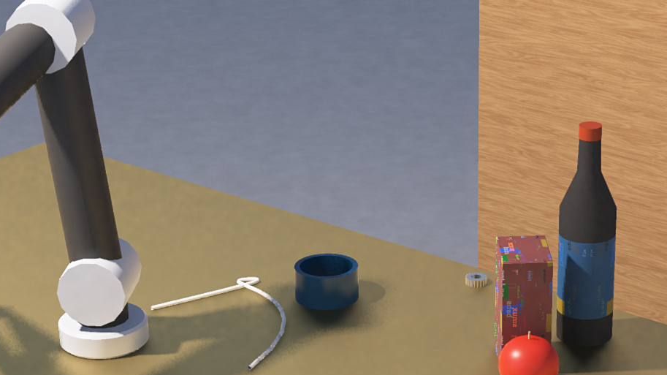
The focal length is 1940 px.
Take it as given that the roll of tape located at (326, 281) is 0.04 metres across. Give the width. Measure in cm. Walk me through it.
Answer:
Physical size ≈ 4.0 cm (given)
No estimate is needed, so the answer is 4.0 cm.
